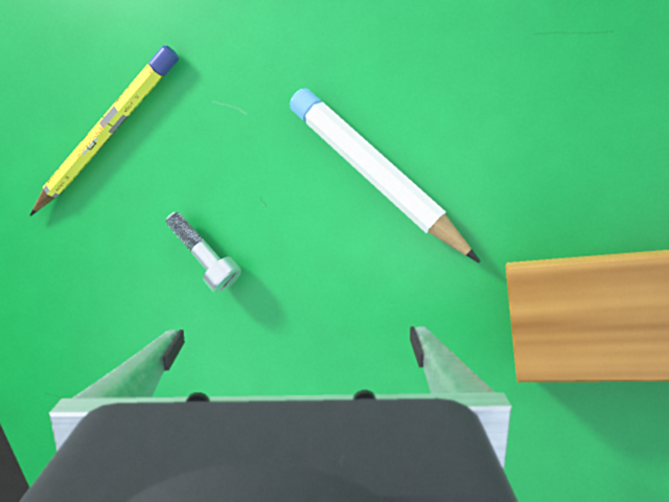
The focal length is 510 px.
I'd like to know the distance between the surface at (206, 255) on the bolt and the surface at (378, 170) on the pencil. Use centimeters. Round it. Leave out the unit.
8
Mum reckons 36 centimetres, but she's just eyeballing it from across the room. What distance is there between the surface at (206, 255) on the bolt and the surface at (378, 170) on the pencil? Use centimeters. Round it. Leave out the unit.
8
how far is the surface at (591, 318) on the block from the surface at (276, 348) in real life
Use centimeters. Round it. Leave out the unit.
12
